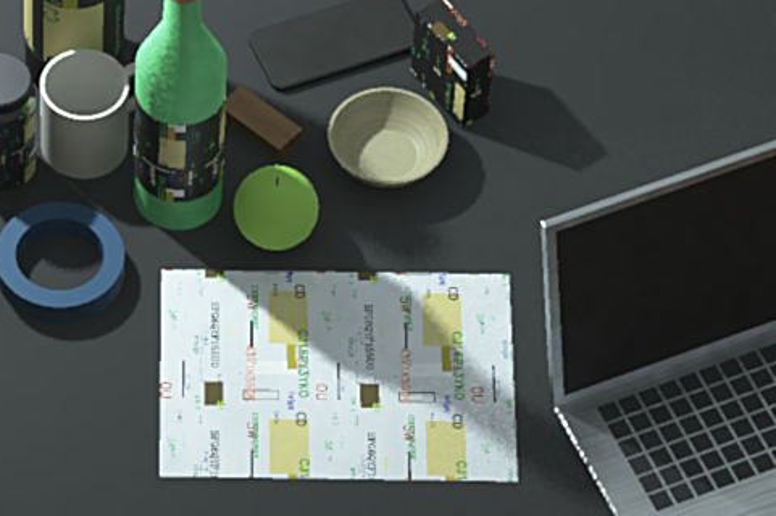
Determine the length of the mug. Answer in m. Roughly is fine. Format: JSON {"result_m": 0.1}
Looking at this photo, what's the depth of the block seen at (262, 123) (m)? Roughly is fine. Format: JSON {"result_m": 4.4}
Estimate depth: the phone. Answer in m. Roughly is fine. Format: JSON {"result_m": 4.4}
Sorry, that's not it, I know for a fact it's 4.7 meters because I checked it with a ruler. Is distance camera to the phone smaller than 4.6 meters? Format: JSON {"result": false}
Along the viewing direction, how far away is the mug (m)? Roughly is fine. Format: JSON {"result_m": 4.7}
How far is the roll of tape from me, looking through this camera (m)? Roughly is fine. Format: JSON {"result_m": 4.5}
